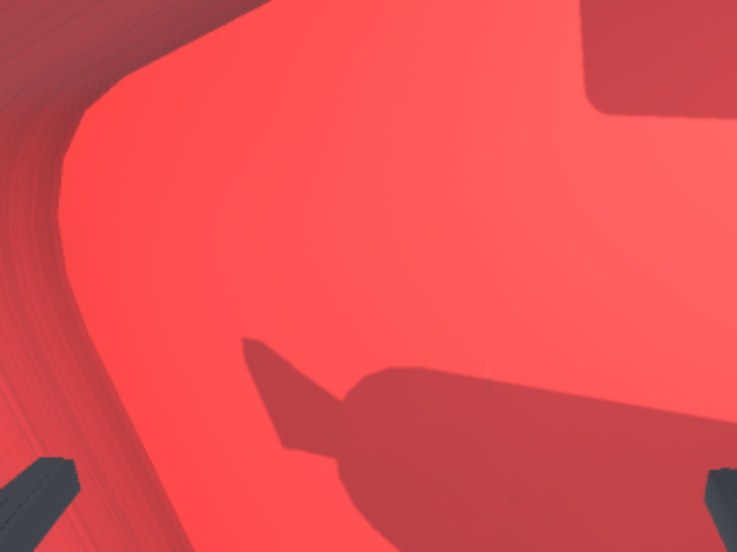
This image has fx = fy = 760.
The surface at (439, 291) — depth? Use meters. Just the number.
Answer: 0.137
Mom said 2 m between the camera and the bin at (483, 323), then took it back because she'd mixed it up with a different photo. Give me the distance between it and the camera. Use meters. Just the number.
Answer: 0.134
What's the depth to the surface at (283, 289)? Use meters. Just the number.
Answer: 0.156
